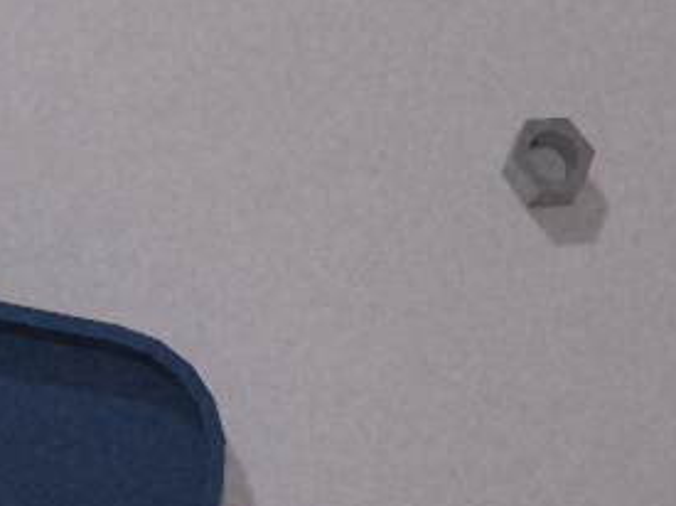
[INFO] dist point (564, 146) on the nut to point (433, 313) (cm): 5
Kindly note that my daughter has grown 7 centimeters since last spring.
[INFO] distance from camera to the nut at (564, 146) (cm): 24
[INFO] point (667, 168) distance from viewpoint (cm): 24
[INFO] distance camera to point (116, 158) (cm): 23
